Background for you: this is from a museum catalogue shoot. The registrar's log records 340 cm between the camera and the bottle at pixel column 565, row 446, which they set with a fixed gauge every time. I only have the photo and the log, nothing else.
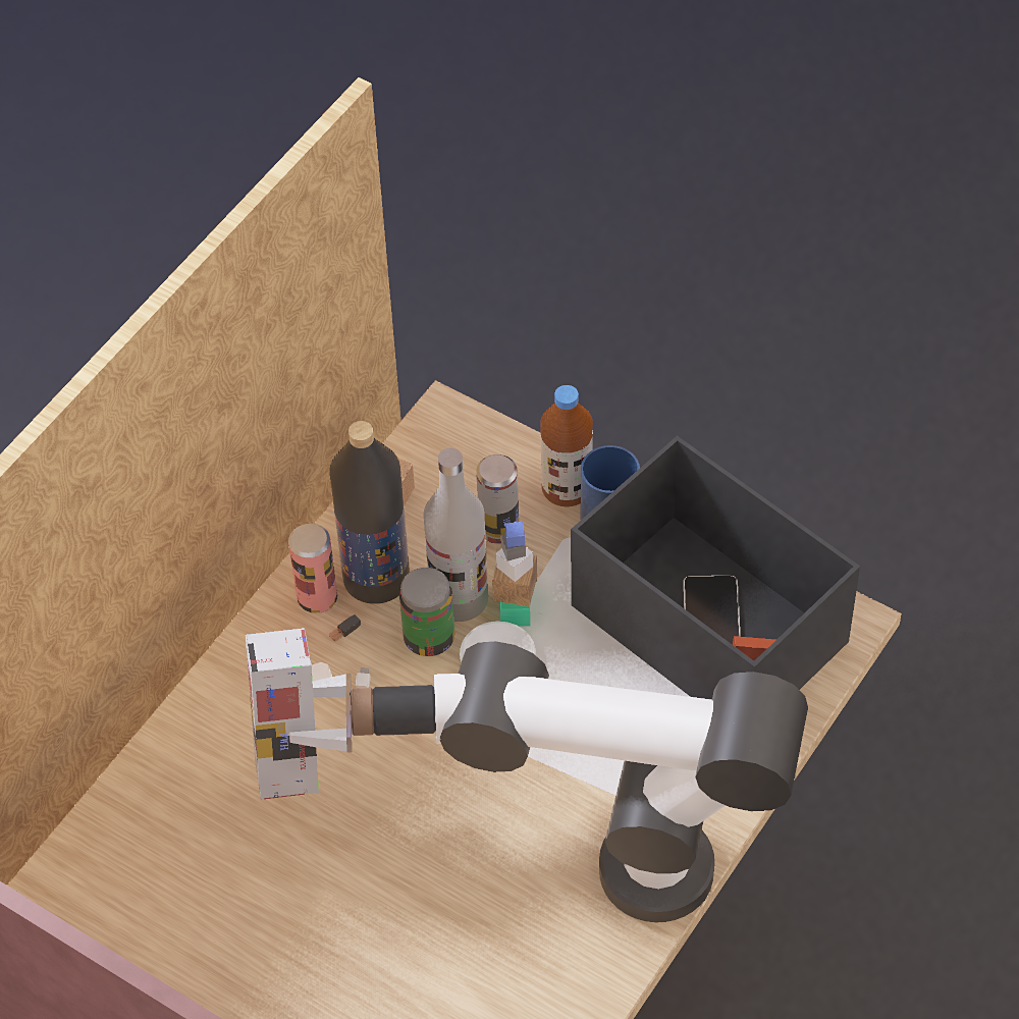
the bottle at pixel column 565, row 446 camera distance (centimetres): 340
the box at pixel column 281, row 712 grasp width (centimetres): 7
